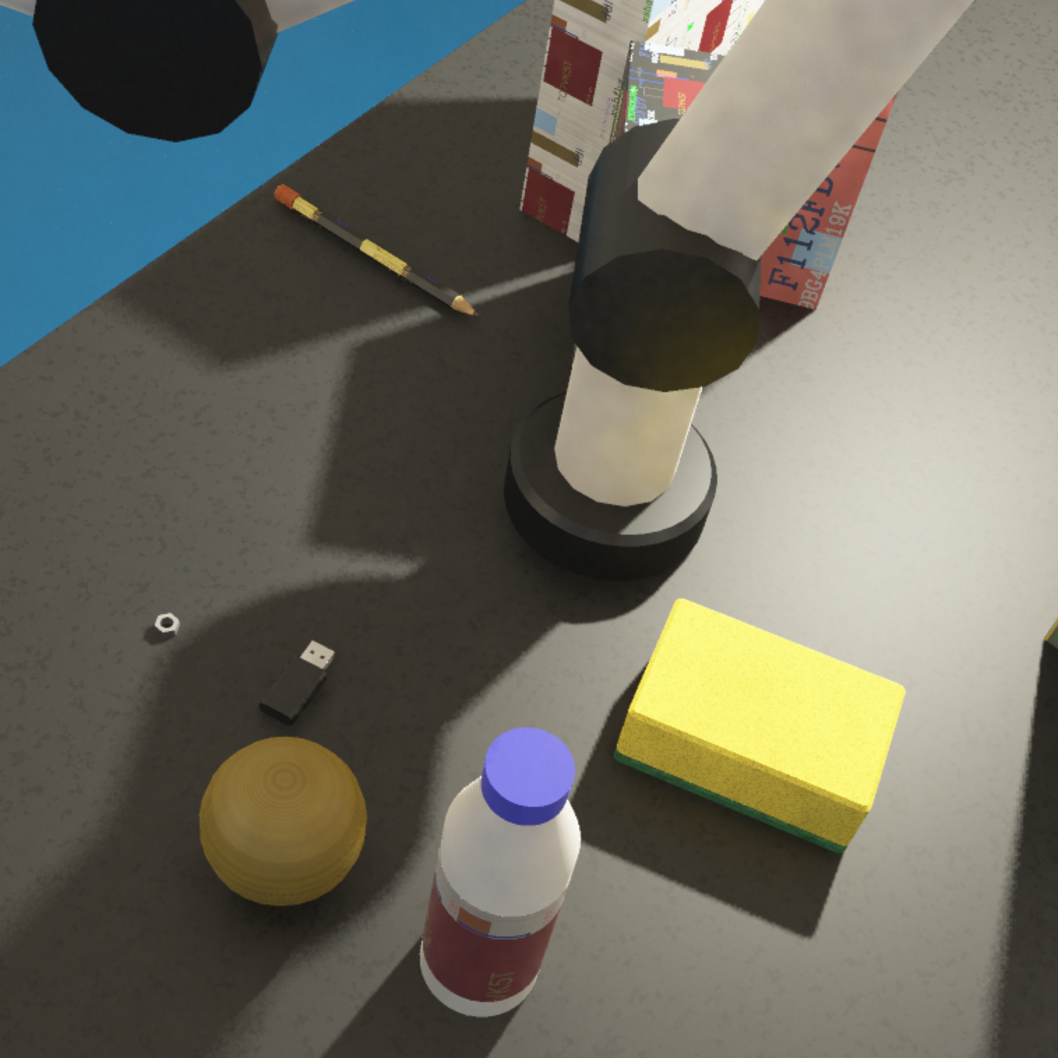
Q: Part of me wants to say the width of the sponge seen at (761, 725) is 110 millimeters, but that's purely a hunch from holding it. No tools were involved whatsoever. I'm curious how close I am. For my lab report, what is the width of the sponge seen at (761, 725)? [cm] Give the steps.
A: Distance from the camera ≈ 68.5 cm
Opposite edges: (643, 675), (880, 773)
Apparent span = √((880 - 643)² + (773 - 675)²) = 256 px
Focal length ≈ 1590 px
Real span = distance from the camera × apparent span / focal length = 68.5 × 256 / 1590 = 11.0 cm
